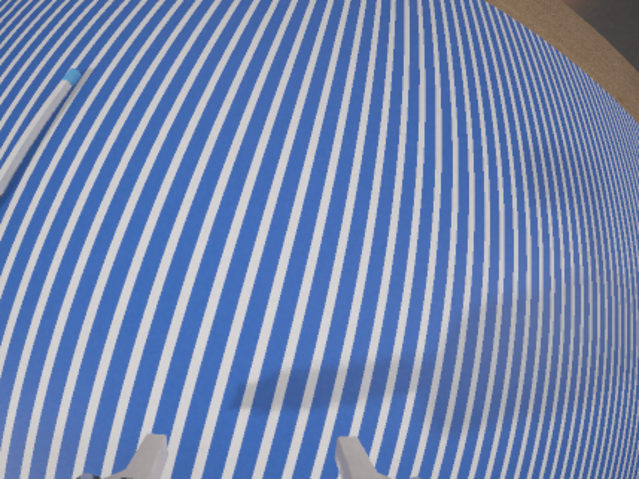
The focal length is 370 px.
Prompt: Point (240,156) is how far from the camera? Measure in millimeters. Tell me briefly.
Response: Approximately 211 millimetres.

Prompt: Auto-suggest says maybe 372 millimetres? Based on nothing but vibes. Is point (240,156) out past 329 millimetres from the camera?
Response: no

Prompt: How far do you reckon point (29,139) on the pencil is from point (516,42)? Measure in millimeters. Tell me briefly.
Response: Looks like 502 millimetres.

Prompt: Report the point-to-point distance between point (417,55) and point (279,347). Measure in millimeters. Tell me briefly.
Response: About 270 millimetres.

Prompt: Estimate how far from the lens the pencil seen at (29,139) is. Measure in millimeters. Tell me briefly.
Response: Approximately 171 millimetres.

